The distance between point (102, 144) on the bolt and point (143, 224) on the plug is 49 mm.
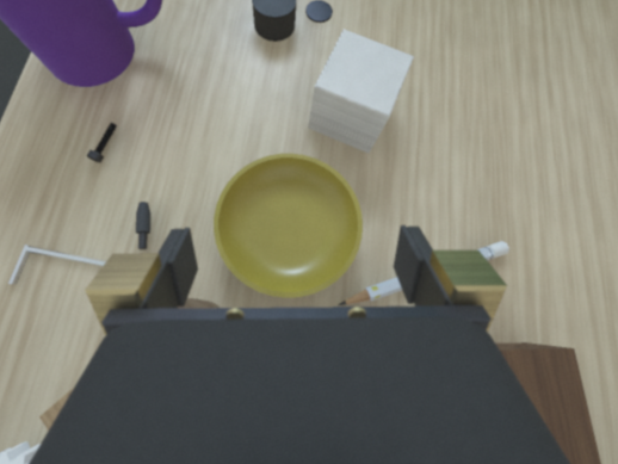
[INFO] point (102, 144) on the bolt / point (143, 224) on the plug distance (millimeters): 49
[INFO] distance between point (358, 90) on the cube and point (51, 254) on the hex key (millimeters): 158
